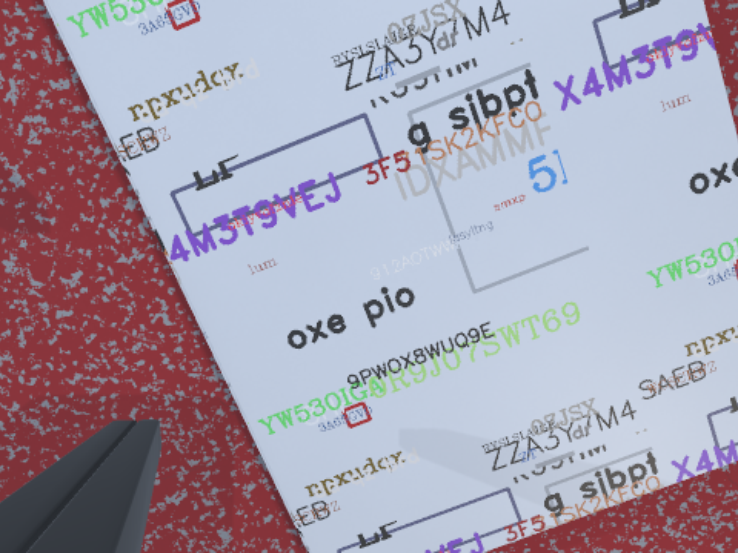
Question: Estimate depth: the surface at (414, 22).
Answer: 134 millimetres

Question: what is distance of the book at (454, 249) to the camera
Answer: 146 millimetres

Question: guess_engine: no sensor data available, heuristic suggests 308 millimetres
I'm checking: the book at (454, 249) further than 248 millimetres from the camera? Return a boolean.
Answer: false

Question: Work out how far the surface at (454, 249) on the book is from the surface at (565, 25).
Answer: 50 millimetres

